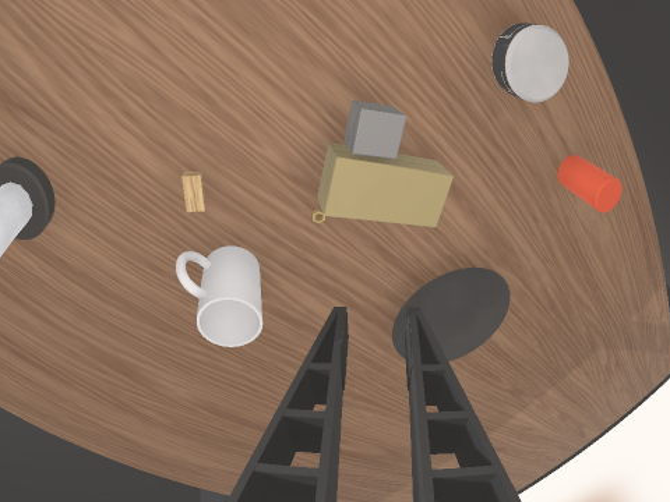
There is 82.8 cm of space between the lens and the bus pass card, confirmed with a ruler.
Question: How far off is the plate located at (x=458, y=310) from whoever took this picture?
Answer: 54 cm.

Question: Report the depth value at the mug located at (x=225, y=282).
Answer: 36.7 cm.

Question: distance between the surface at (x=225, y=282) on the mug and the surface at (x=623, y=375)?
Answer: 109.3 cm.

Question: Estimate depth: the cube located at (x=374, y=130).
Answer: 33.6 cm.

